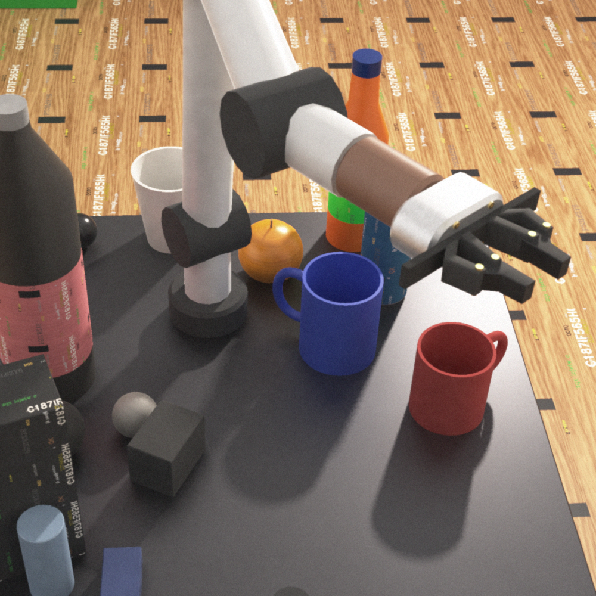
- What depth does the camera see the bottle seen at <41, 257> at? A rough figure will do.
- About 96 cm.
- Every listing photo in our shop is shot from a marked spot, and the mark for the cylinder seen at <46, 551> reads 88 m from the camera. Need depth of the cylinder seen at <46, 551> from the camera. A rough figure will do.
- It looks closer to 88 cm, so I'd double-check that 88 m.
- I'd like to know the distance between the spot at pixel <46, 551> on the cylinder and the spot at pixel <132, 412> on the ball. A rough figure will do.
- Estimated: 18 cm.
